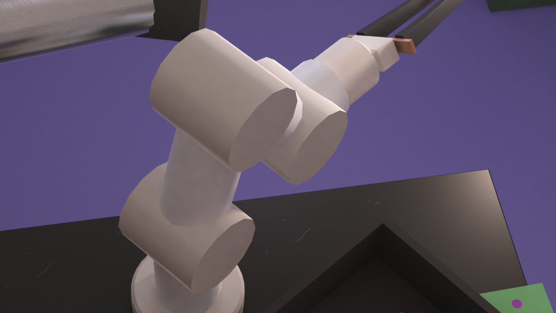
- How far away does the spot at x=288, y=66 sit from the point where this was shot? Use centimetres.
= 264
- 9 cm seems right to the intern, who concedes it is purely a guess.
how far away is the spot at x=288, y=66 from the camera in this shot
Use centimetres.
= 264
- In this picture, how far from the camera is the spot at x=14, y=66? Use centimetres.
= 260
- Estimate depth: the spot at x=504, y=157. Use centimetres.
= 253
